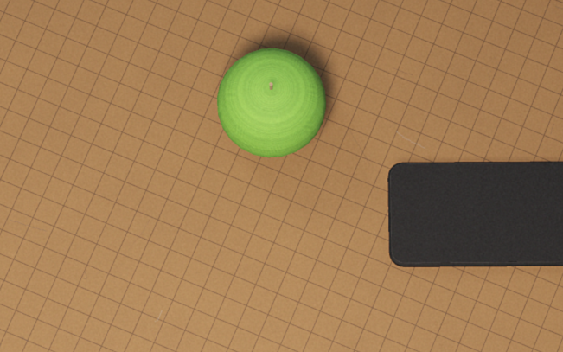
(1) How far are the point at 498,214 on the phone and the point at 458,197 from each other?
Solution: My estimate is 0.03 m.
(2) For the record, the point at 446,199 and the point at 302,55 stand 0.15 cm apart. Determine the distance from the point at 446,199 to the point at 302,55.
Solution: About 0.15 m, going by the photo. Is 0.15 cm a typo?
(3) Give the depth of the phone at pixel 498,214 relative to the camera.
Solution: It's roughly 1.66 m from the lens.
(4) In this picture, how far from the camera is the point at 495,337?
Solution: That's 1.65 m.
